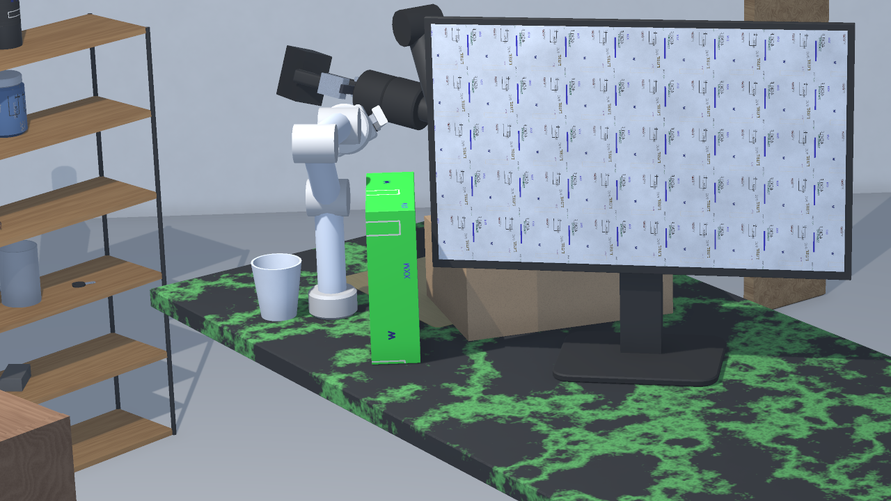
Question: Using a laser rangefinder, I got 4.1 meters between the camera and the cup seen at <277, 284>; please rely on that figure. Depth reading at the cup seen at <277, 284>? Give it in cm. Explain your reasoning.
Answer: Depth = 410.0 cm (from the question)
So the depth is 410.0 cm.
